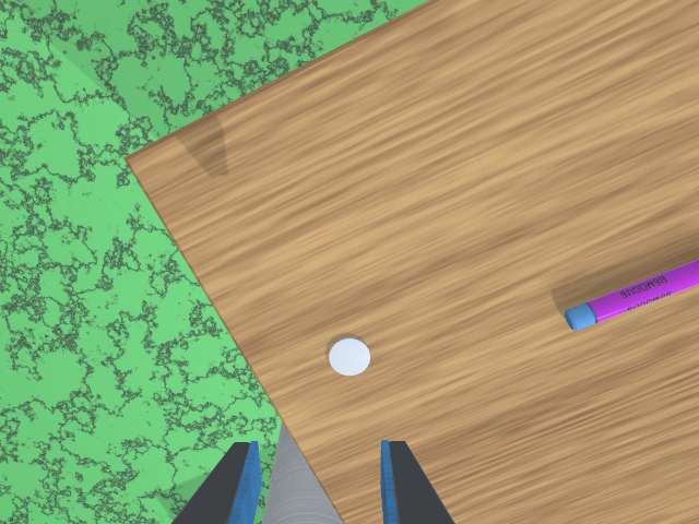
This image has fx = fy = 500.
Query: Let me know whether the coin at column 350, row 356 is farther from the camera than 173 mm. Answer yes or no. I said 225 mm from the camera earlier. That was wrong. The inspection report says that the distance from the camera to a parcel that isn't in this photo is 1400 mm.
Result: yes
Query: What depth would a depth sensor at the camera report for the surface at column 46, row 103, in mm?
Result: 1059 mm
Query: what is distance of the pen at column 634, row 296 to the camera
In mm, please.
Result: 216 mm
